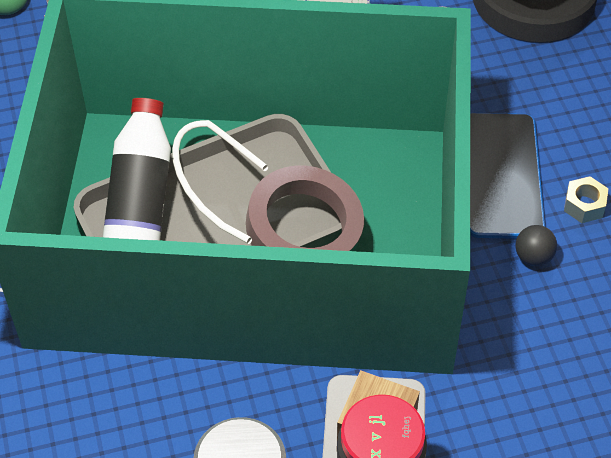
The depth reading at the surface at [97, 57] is 135.7 cm.
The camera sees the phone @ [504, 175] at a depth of 137 cm.
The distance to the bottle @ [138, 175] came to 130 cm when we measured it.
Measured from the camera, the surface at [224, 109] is 144.5 cm away.
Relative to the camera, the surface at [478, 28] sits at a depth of 154.2 cm.
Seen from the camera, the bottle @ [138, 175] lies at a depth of 130 cm.
